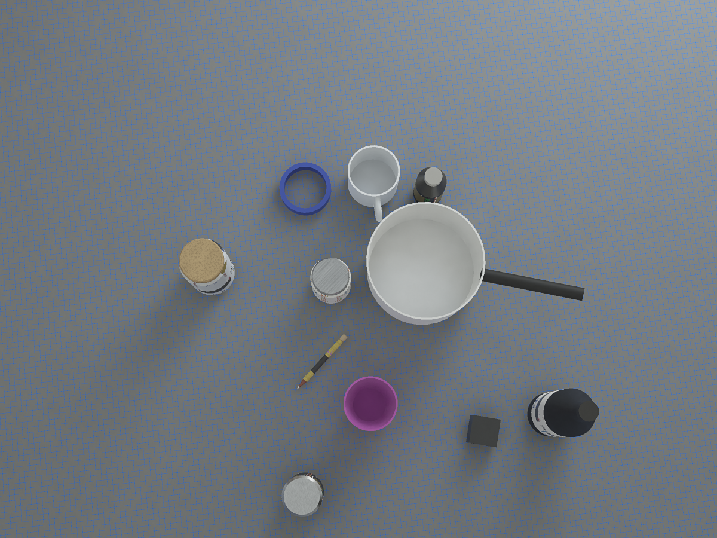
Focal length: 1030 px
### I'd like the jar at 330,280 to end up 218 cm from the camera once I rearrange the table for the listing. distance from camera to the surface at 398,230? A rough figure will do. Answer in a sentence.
The surface at 398,230 has a depth from the camera of 185 cm.

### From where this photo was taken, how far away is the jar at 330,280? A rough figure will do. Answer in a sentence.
The camera is separated from the jar at 330,280 by 173 cm.

